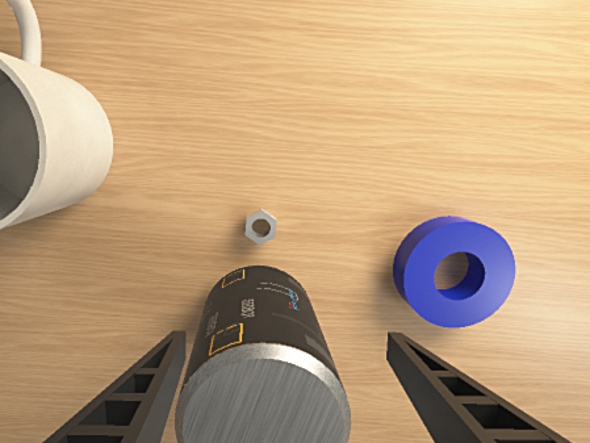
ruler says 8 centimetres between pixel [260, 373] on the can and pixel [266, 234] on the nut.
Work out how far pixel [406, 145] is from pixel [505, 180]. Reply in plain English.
5.1 centimetres
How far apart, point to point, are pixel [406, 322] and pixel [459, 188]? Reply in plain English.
Straight line: 7.2 centimetres.
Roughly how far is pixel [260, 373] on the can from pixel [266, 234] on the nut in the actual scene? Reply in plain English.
Straight line: 8 centimetres.
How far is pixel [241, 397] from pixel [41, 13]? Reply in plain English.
It comes to 17.7 centimetres.
